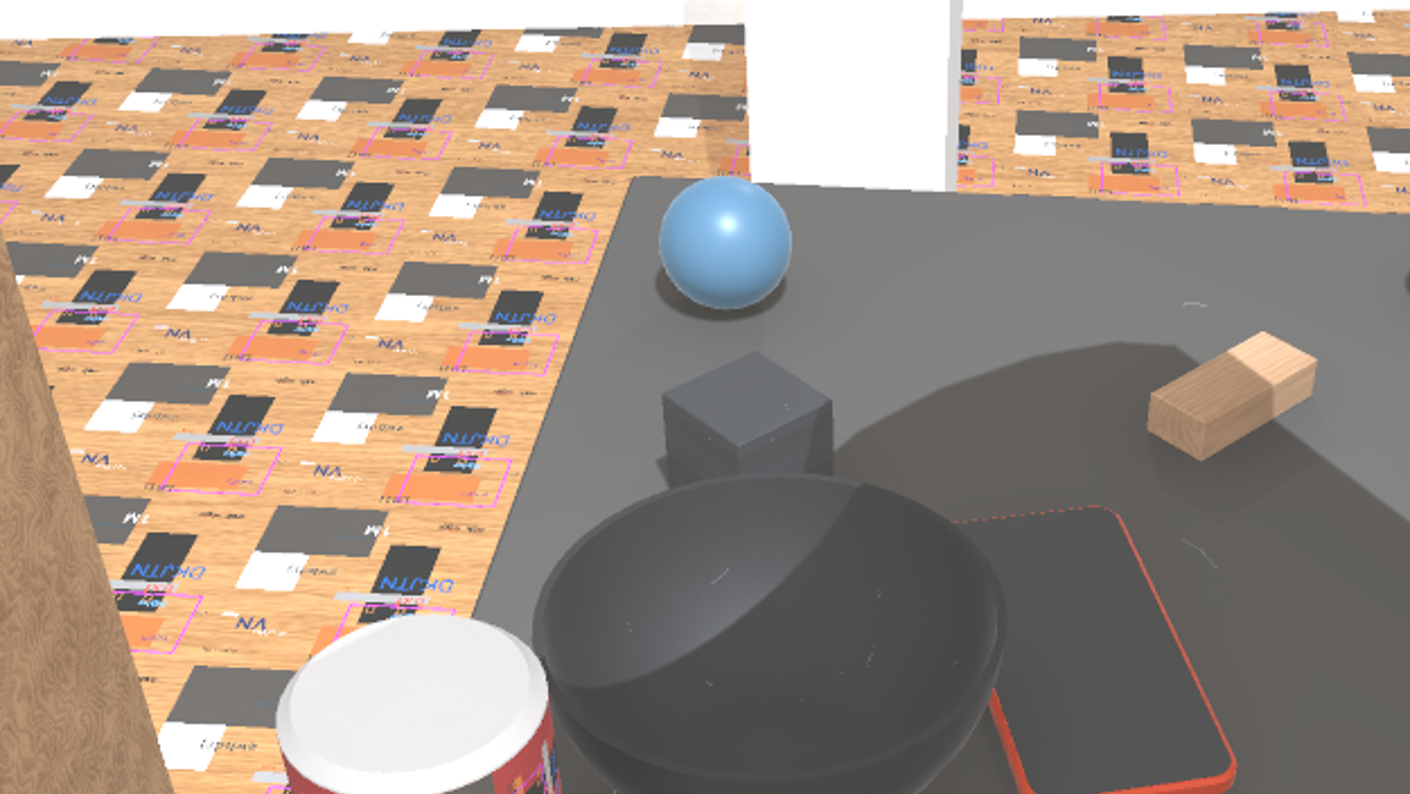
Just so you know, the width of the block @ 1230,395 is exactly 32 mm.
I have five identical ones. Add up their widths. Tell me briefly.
That comes to 160 mm.

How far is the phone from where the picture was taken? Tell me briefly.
Depth: 664 mm.

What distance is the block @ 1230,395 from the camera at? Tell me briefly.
776 mm.

